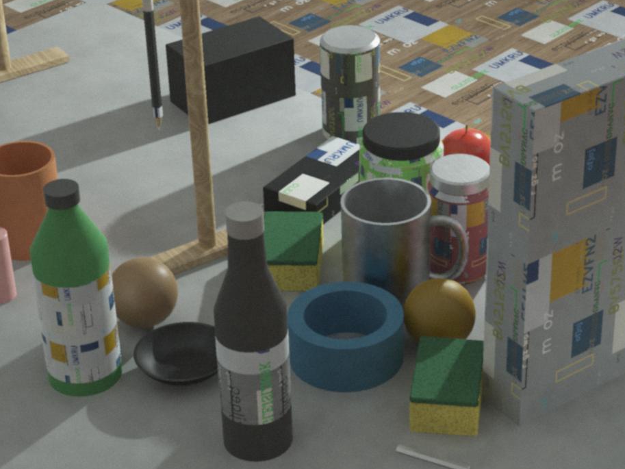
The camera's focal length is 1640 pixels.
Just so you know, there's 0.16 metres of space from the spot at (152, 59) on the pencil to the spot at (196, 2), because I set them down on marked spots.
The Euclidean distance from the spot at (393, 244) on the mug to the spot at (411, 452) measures 0.25 metres.
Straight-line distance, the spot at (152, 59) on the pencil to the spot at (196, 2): 0.16 metres.
